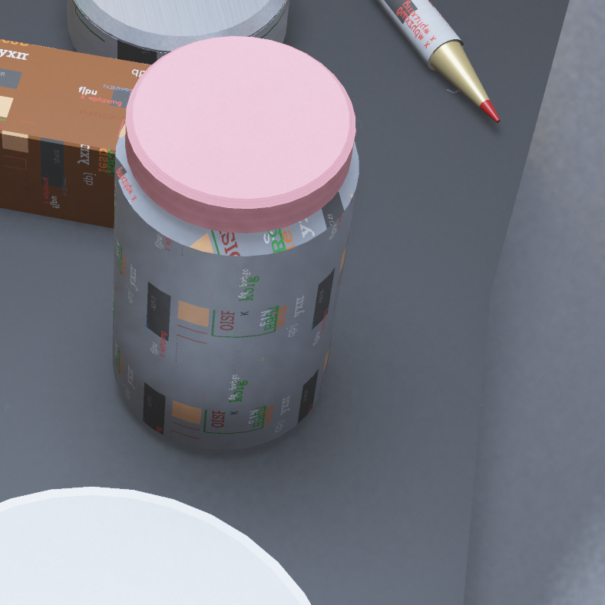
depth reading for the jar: 57 centimetres
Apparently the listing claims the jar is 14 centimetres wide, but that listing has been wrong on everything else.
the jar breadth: 7 centimetres
